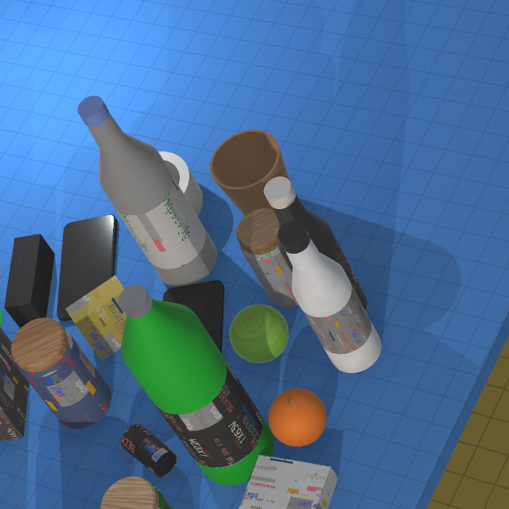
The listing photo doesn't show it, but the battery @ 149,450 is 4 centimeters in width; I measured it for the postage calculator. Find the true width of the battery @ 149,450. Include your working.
Physical size = 4.0 cm (given)
There's nothing to calculate: the width is 4.0 cm.
